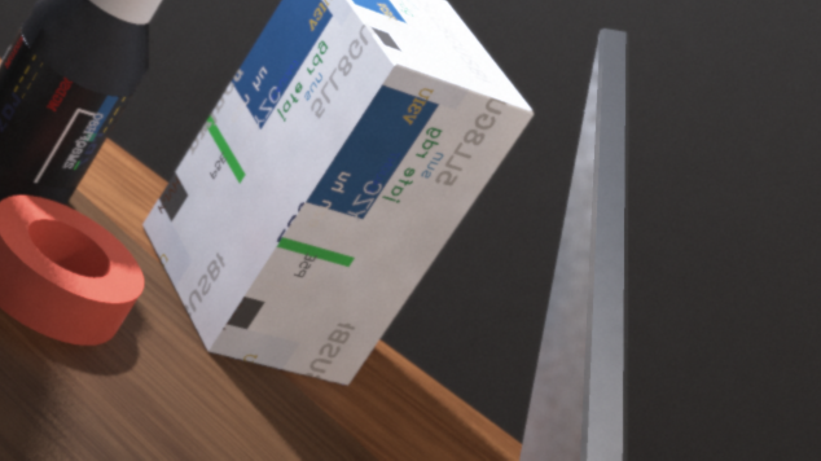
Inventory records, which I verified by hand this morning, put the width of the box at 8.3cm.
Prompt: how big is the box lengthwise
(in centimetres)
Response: 13.1cm

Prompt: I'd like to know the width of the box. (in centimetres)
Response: 8.3cm

